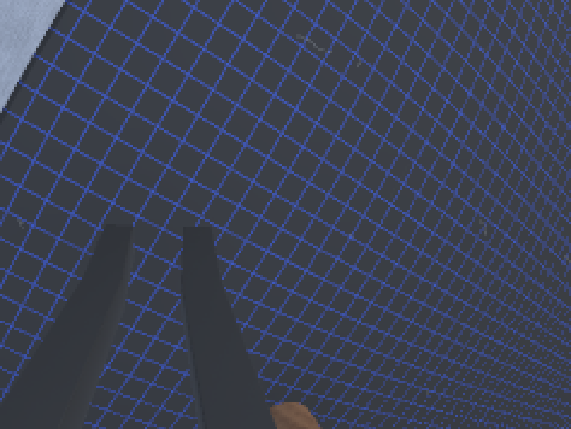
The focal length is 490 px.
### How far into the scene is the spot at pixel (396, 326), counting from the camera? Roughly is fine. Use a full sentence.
Measured from the camera, the spot at pixel (396, 326) is 22 cm away.

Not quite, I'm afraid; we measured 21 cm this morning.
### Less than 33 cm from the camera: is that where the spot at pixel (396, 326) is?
yes

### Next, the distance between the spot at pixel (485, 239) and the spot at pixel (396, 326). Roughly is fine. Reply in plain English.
Straight-line distance, the spot at pixel (485, 239) to the spot at pixel (396, 326): 6 cm.

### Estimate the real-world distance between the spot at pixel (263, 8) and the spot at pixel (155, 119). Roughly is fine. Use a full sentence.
The segment joining the spot at pixel (263, 8) and the spot at pixel (155, 119) has a length of 5 cm.

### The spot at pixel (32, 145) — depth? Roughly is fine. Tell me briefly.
The depth of the spot at pixel (32, 145) is 13 cm.

